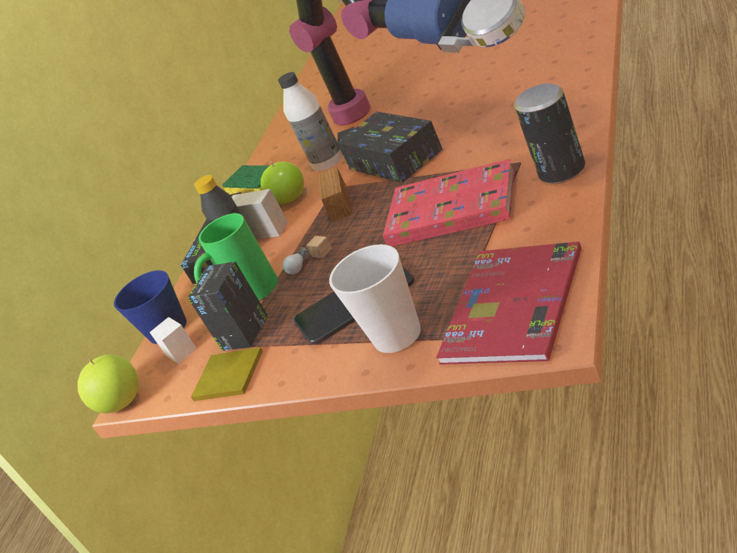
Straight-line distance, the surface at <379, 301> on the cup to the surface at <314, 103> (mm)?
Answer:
566 mm
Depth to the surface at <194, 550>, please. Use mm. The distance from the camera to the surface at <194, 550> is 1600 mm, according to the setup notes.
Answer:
1600 mm
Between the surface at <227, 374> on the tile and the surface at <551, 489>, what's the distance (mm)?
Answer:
1052 mm
